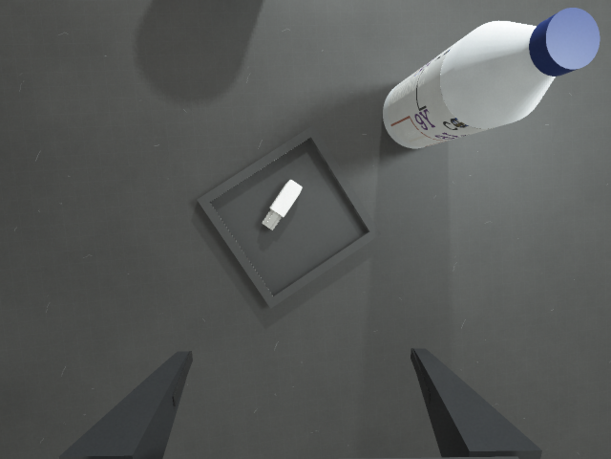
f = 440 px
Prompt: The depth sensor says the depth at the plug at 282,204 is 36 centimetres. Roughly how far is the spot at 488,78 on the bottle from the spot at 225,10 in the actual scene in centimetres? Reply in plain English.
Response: The Euclidean distance from the spot at 488,78 on the bottle to the spot at 225,10 measures 22.3 centimetres.

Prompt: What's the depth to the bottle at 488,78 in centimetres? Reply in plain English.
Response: In camera coordinates, the bottle at 488,78 has a depth of 24 centimetres.

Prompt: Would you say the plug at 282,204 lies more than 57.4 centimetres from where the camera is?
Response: No

